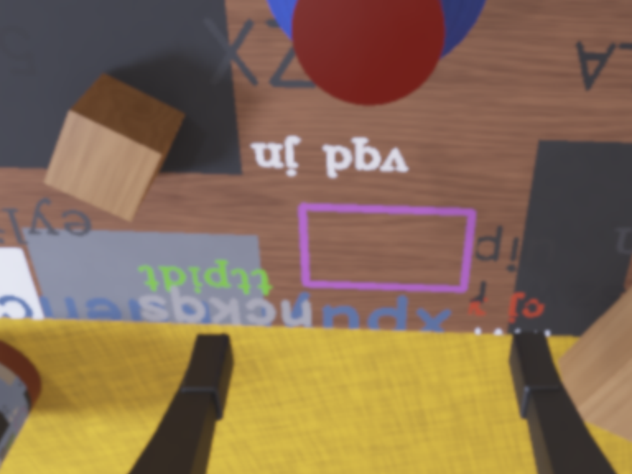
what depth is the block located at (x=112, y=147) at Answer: About 11.9 inches from the camera.
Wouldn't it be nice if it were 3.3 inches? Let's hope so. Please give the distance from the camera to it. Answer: Somewhere near 11.9 inches.
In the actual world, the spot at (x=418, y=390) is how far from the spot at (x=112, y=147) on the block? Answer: Estimated: 9 inches.
